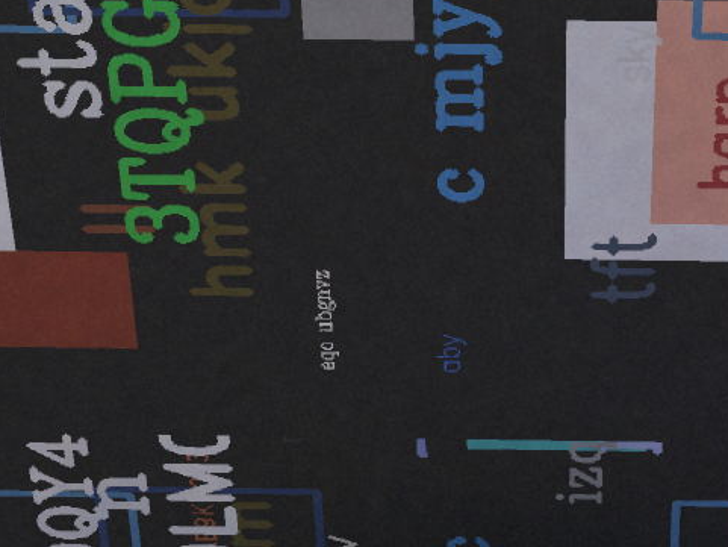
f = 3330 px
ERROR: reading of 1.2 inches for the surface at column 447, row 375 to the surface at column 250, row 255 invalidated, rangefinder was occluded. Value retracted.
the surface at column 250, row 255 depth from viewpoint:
12 inches
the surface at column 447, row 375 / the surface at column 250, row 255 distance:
0.9 inches
